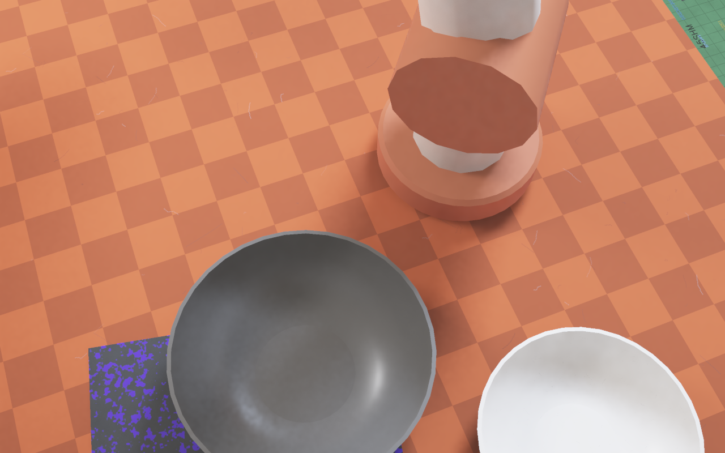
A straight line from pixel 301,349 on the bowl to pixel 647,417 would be 10.6 in long.
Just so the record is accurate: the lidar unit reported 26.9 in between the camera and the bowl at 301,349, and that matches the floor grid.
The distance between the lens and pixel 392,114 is 29.6 in.
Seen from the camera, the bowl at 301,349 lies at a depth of 26.9 in.
